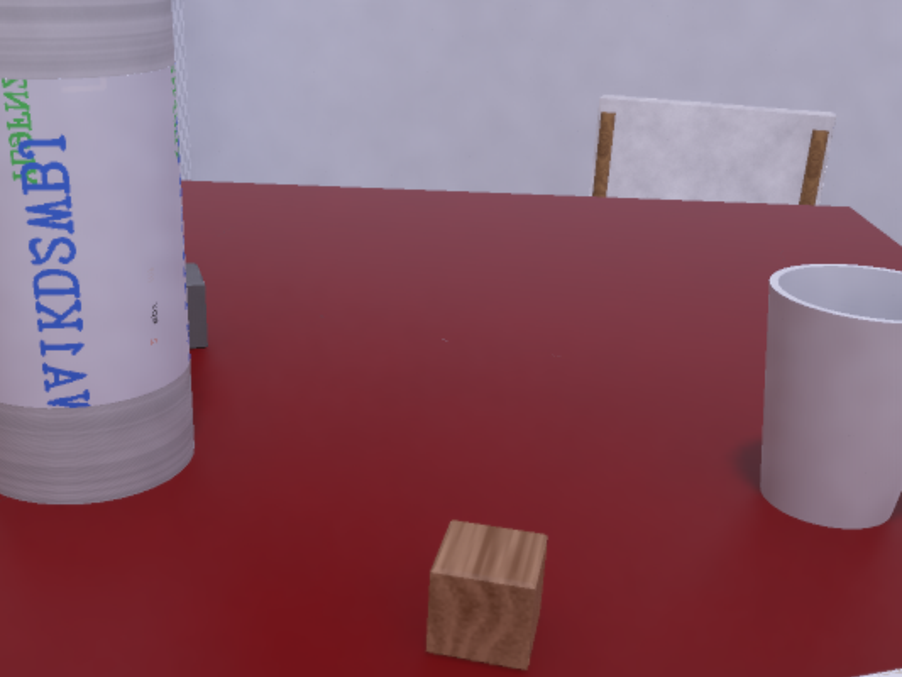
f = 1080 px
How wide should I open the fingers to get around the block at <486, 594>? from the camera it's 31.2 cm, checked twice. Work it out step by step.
Distance = 31.2 cm (given)
Opposite edges: (430, 586), (540, 603)
Size in pixels = √((540 − 430)² + (603 − 586)²) = 111 px
Actual size = distance × size in pixels ÷ focal length = 31.2 × 111 ÷ 1080 = 3.2 cm
